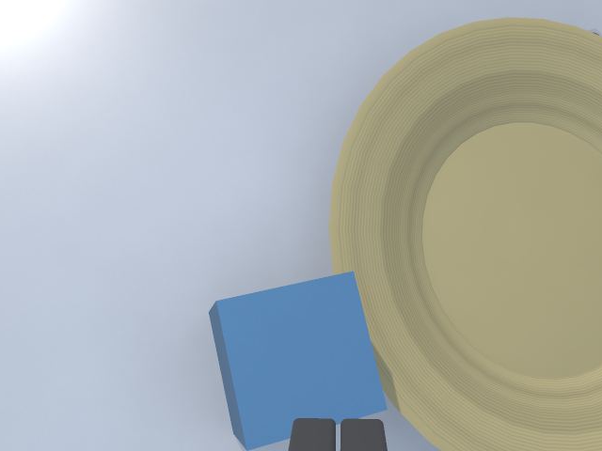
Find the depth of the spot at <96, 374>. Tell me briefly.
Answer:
About 18.8 cm.
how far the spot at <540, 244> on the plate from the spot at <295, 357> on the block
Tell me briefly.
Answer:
11.4 cm
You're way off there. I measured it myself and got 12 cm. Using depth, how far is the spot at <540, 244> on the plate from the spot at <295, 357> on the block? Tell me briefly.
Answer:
Straight line: 12 cm.
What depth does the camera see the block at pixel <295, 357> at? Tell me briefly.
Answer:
Depth: 17.1 cm.
